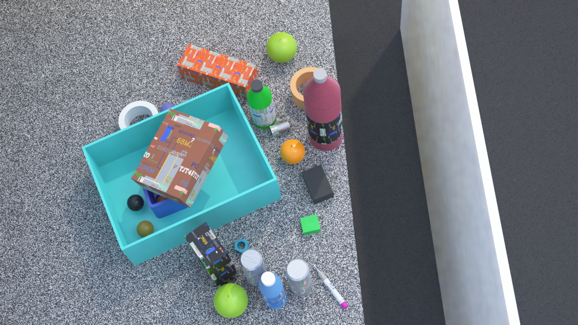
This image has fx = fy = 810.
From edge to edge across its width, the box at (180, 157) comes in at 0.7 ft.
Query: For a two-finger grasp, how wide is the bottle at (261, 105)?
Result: 0.3 ft wide.
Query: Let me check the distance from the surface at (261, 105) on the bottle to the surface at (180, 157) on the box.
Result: 1.1 ft
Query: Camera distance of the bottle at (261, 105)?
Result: 8.7 ft from the camera.
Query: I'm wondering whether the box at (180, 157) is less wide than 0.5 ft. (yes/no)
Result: No
